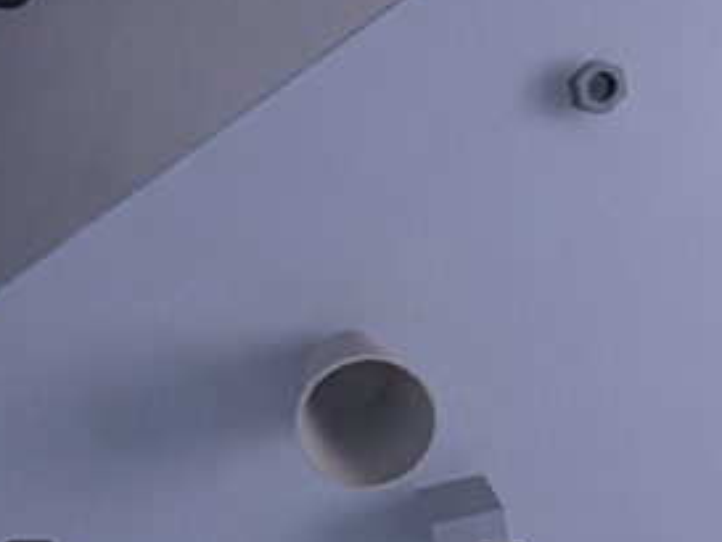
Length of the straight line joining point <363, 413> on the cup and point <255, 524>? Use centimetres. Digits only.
12.6
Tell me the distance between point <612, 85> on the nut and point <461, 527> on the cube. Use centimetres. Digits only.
32.5
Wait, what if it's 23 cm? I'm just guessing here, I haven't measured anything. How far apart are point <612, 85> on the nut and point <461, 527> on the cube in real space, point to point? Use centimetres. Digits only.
32.5
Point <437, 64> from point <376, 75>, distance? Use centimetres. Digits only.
4.2
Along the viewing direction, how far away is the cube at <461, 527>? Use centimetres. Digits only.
54.6
